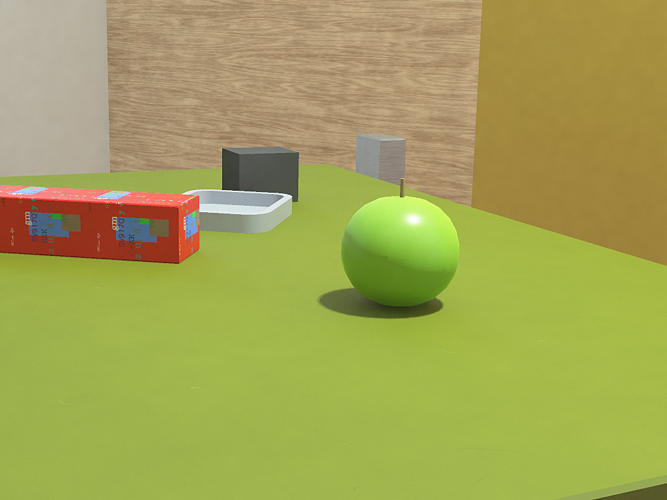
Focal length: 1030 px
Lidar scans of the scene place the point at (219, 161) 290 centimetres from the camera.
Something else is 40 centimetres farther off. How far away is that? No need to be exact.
330 centimetres
